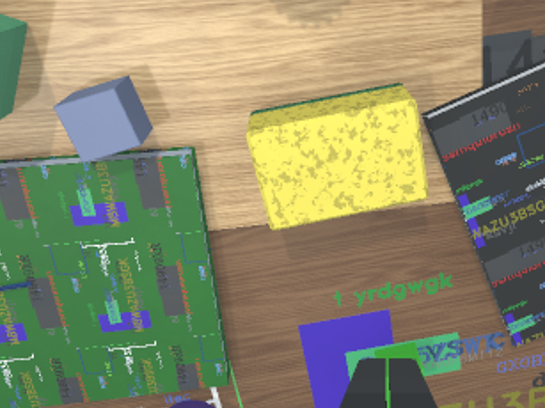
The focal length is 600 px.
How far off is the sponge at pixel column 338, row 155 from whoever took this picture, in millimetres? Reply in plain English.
Along the camera's viewing axis, the sponge at pixel column 338, row 155 is 305 millimeters out.
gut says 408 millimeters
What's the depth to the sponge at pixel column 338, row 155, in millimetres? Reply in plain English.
The camera is separated from the sponge at pixel column 338, row 155 by 305 millimeters.
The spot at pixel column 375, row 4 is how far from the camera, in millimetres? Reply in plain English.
Along the camera's viewing axis, the spot at pixel column 375, row 4 is 313 millimeters out.
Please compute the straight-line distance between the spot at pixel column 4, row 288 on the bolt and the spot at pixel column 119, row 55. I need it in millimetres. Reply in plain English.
Measured point to point, the spot at pixel column 4, row 288 on the bolt and the spot at pixel column 119, row 55 are 147 millimeters apart.
